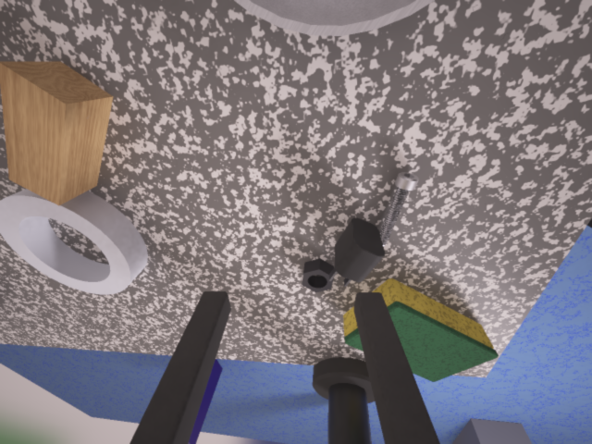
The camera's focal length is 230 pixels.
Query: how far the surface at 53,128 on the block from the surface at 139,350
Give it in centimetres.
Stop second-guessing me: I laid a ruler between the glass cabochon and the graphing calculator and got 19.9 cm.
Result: 35.2 cm.
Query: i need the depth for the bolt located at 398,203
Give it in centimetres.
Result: 15.3 cm.
